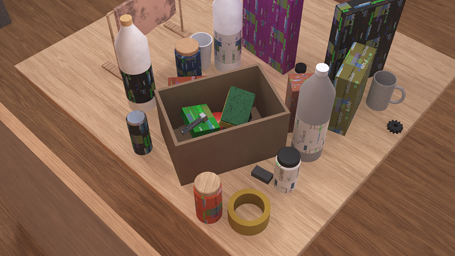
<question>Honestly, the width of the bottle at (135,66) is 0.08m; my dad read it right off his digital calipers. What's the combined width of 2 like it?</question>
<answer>That comes to 0.16m.</answer>
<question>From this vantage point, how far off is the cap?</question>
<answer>The distance from the camera to the cap is 1.43m.</answer>
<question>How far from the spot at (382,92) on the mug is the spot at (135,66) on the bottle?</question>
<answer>A string stretched from the spot at (135,66) on the bottle to the spot at (382,92) on the mug would measure 0.66m.</answer>
